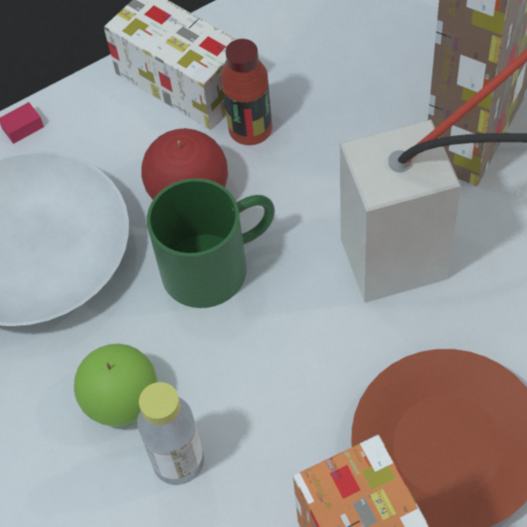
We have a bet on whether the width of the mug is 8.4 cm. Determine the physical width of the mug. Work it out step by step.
Distance ~ 107.8 cm
Opposite edges: (148, 229), (244, 256)
Span in pixels = sqrt((244 - 148)**2 + (256 - 229)**2) = 100 px
Focal length ~ 1220 px
True span = distance * span in pixels / focal length = 107.8 * 100 / 1220 = 8.8 cm
